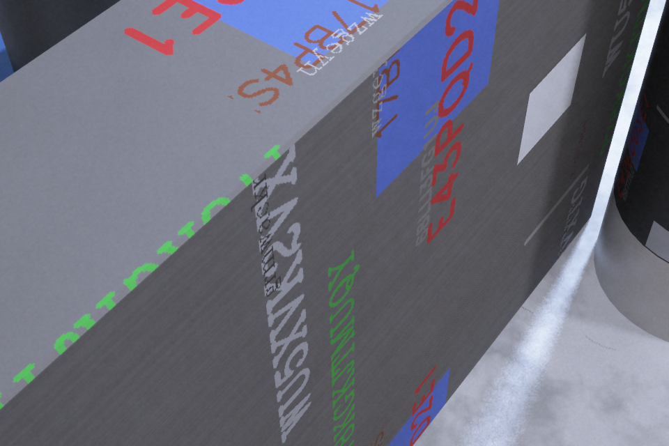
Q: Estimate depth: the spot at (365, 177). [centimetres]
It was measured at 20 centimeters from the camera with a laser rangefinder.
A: 20 centimetres.
